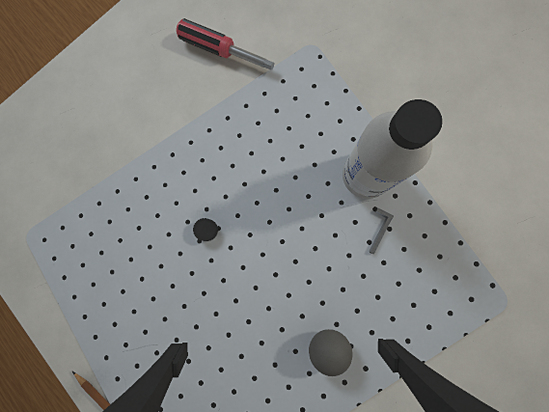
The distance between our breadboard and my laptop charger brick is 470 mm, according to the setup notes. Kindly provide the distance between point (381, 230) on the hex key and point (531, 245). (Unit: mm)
155
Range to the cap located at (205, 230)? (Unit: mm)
338
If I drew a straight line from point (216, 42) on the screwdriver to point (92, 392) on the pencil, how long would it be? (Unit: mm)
414
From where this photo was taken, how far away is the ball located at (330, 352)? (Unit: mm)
285
